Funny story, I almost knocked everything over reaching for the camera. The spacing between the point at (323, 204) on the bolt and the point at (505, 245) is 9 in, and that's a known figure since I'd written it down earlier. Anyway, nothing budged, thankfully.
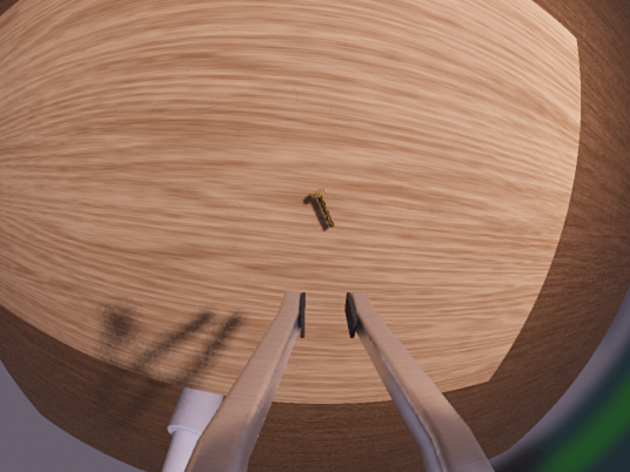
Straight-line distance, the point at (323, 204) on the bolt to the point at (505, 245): 9 in.
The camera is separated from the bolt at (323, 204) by 8 in.
